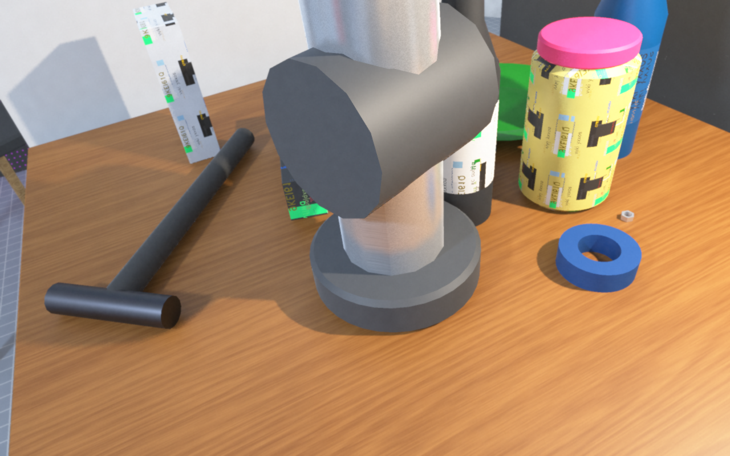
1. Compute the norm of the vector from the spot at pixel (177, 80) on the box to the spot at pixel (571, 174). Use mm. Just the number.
411
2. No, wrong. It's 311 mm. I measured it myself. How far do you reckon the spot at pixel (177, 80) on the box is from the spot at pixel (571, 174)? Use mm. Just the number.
311
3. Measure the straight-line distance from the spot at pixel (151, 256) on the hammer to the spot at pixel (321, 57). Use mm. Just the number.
200
